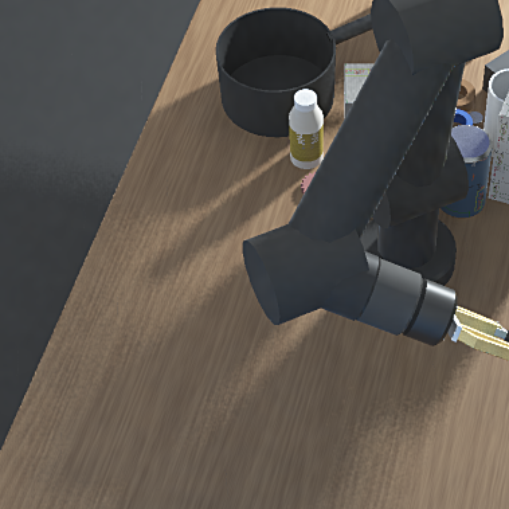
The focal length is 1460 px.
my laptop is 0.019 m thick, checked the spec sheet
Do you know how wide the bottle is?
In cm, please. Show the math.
Depth ≈ 198.9 cm
Opposite edges: (289, 129), (322, 129)
Apparent size = 322 − 289 = 33 px
Physical size = depth × apparent size / focal length = 198.9 × 33 / 1460 = 4.5 cm
